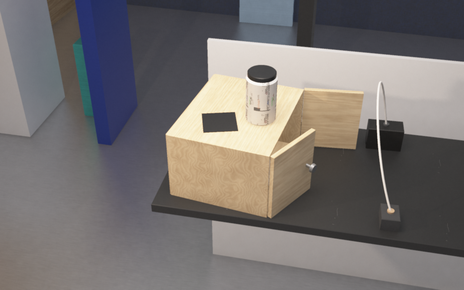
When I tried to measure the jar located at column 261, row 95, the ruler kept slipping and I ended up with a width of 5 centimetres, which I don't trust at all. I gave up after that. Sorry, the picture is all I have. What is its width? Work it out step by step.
Distance from the camera ≈ 159.4 cm
Edges: (246, 95), (276, 95)
Size in pixels = 276 − 246 = 30 px
Focal length ≈ 590 px
True size = distance from the camera × size in pixels / focal length = 159.4 × 30 / 590 = 8.1 cm
